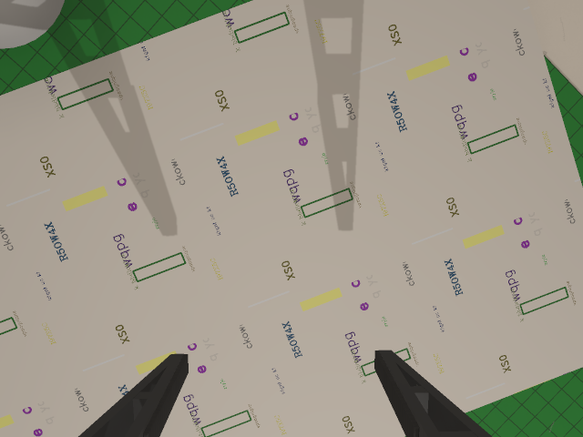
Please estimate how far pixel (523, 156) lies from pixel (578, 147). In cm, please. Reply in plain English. Around 2.6 centimetres, point to point.
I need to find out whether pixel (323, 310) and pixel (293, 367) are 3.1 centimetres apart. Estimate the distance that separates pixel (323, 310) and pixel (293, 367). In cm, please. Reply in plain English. Approximately 3 centimetres.
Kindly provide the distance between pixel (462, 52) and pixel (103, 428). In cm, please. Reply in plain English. They're about 18.8 centimetres apart.
